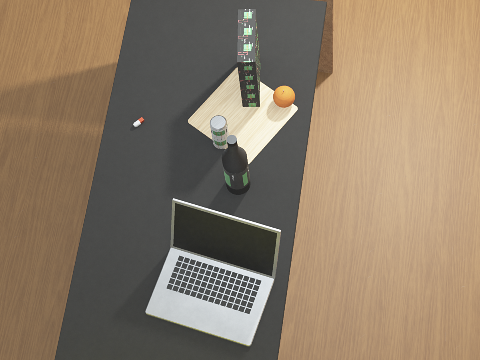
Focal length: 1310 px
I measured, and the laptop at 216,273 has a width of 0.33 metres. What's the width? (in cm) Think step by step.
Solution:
Real size = 33.0 cm (as stated)
No estimate is needed, so the answer is 33.0 cm.
